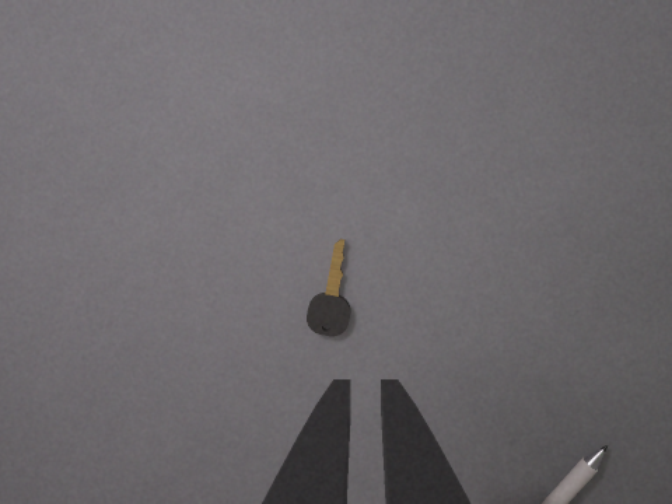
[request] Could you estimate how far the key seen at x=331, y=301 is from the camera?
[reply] The distance from the camera to the key seen at x=331, y=301 is 23.4 cm.
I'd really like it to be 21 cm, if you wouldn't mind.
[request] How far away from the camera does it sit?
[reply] The key seen at x=331, y=301 sits 23.4 cm from the camera.
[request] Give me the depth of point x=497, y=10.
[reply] The range from the camera to point x=497, y=10 is 20.5 cm.
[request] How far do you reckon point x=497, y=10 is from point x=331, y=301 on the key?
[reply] Taking depth into account, point x=331, y=301 on the key and point x=497, y=10 are 14.9 cm apart.
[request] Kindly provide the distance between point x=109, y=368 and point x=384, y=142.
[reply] A string stretched from point x=109, y=368 to point x=384, y=142 would measure 17.9 cm.
